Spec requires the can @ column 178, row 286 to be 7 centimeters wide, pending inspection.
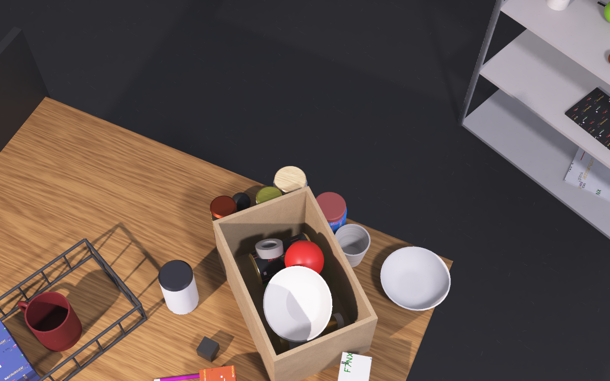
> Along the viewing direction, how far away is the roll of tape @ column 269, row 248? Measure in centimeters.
It's 145 centimeters away.
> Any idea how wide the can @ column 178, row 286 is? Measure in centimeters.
The can @ column 178, row 286: about 6 centimeters.
